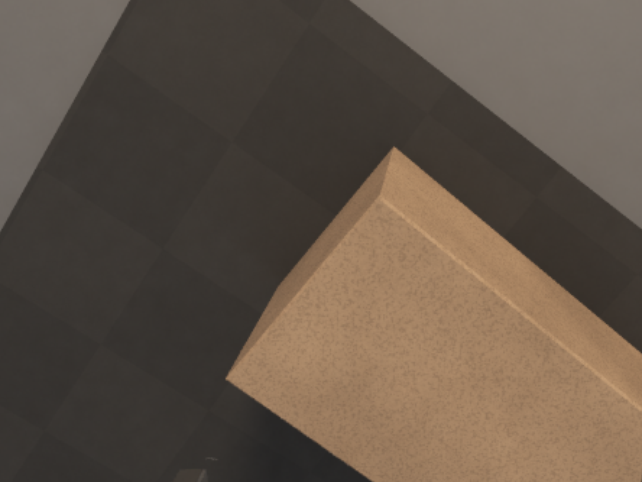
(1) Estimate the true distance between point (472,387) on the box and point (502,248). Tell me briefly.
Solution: Somewhere around 6.1 cm.
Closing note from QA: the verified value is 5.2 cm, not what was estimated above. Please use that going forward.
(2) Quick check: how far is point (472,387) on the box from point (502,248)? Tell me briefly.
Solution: 5.2 cm, as you mentioned.
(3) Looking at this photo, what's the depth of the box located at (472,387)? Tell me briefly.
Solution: It's 16 cm away.
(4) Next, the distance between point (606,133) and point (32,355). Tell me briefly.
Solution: 20 cm
